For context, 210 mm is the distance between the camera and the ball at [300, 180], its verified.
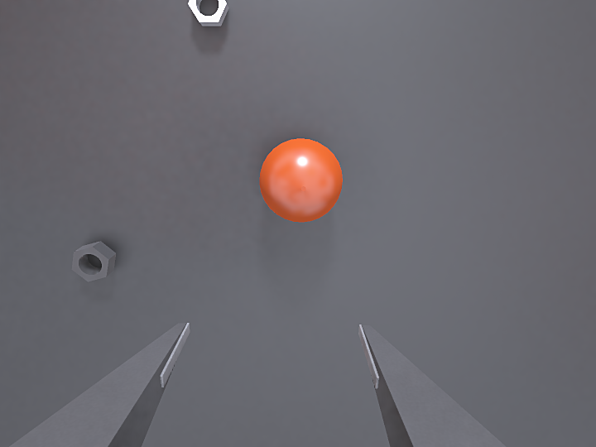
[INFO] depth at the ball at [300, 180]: 210 mm.
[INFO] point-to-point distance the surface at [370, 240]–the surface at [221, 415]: 202 mm.
